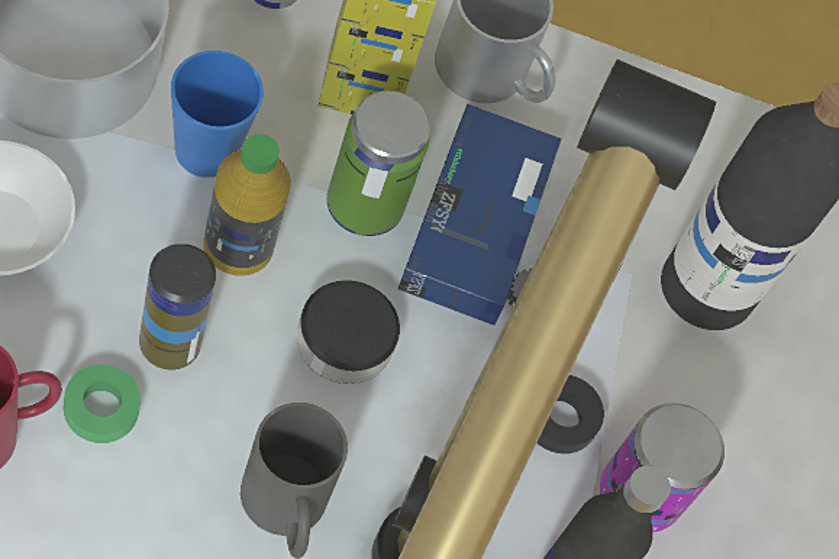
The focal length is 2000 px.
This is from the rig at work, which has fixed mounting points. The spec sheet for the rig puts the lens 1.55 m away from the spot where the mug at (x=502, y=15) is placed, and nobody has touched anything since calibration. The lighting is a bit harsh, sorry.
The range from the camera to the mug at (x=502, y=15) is 1.55 m.
